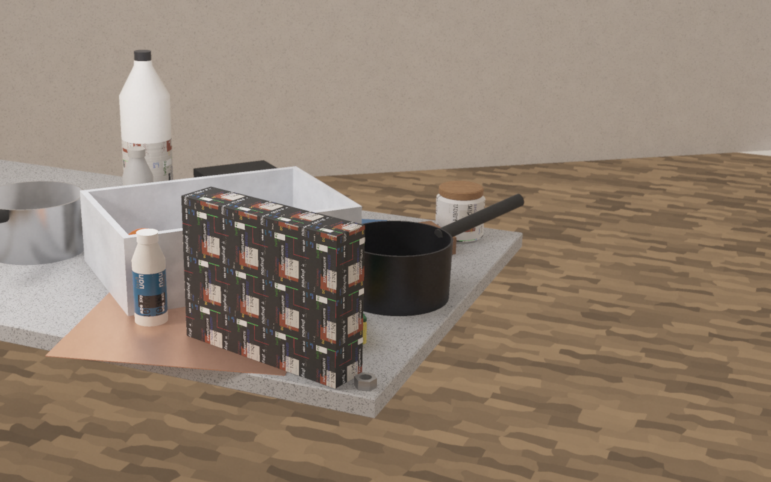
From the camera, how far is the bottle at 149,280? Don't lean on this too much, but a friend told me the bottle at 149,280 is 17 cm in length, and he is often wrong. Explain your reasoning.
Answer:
Actual size ≈ 14.1 cm
Endpoints: (147, 229), (151, 325)
Size in pixels = √((151 − 147)² + (325 − 229)²) = 96 px
Focal length ≈ 1120 px
Depth = focal length × actual size / size in pixels = 1120 × 14.1 / 96 = 164.5 cm
